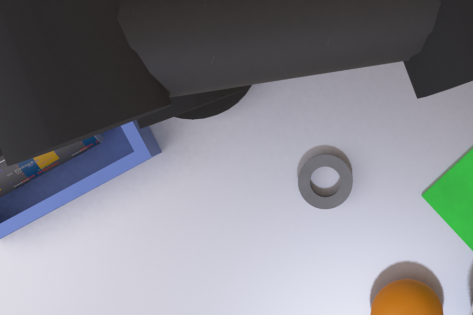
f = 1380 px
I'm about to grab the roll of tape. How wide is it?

6 centimetres

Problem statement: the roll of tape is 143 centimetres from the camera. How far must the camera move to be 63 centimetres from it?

80 centimetres

